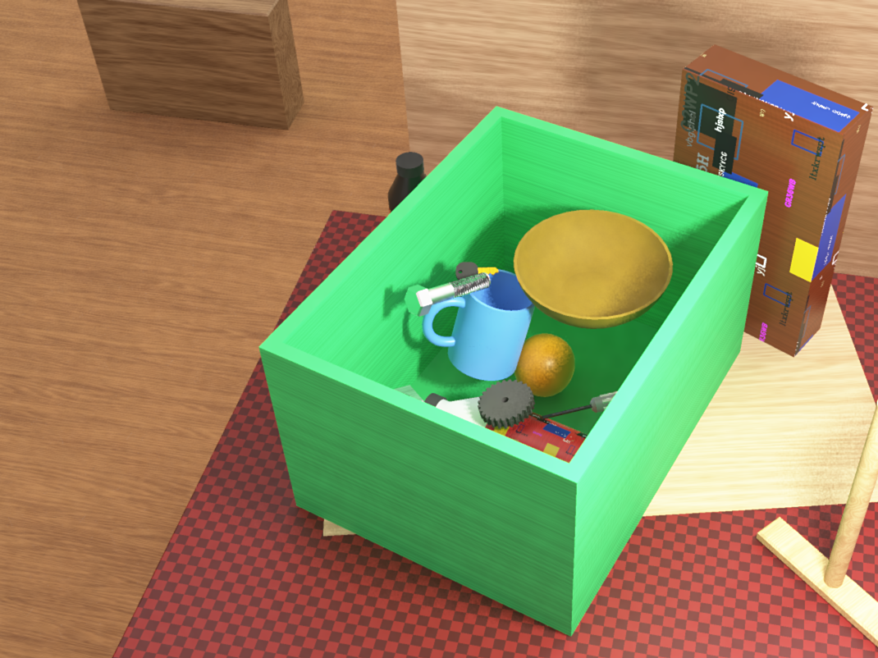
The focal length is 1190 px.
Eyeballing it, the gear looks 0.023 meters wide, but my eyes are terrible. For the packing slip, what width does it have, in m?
0.052 meters
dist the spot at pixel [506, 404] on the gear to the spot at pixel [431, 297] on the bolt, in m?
0.124 meters
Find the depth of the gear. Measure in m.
1.129 meters
